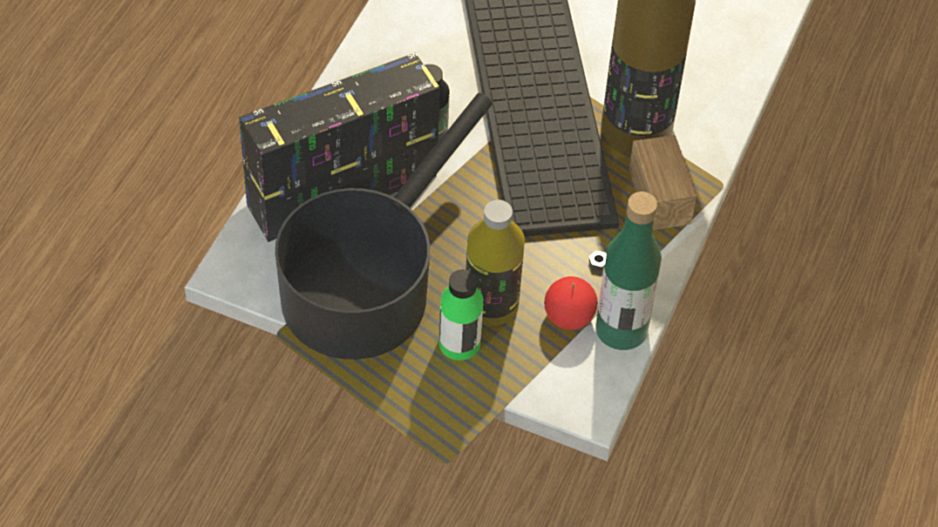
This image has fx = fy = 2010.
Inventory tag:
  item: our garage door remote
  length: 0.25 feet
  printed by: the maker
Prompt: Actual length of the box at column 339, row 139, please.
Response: 0.8 feet

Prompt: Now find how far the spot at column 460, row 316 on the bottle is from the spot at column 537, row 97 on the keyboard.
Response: 1.3 feet

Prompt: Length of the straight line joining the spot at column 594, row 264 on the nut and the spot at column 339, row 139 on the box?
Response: 1.1 feet

